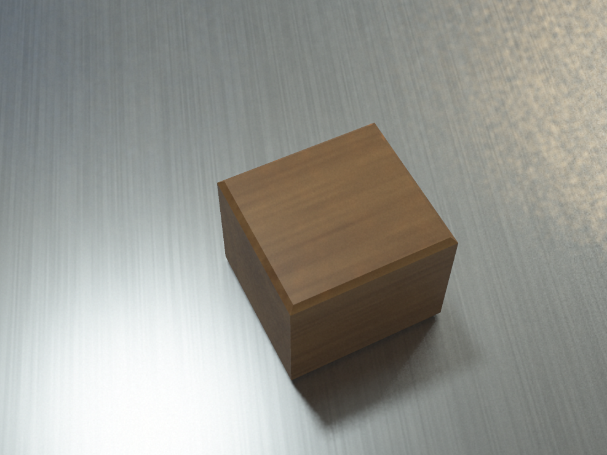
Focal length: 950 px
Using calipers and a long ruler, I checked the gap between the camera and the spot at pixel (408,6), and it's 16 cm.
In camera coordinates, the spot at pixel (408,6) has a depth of 16 cm.
